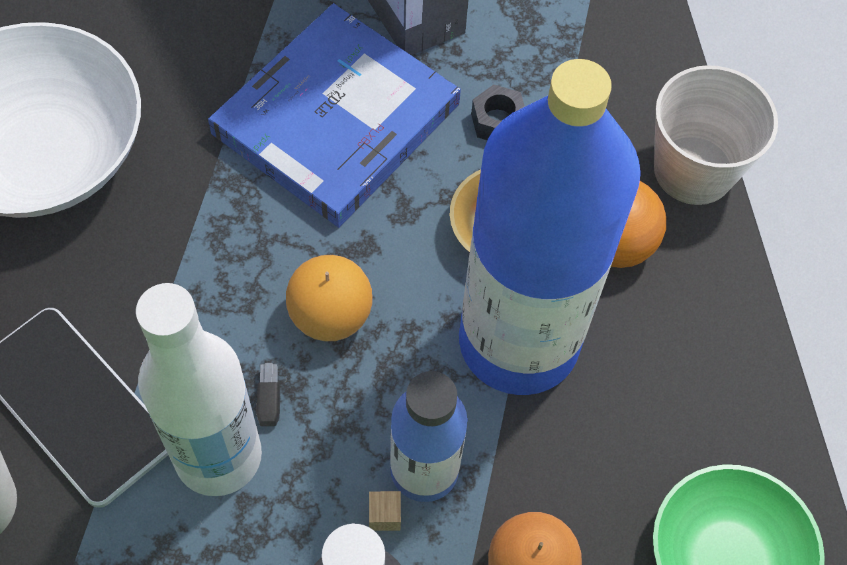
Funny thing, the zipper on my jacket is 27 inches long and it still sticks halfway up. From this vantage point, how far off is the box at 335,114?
37.5 inches, roughly.
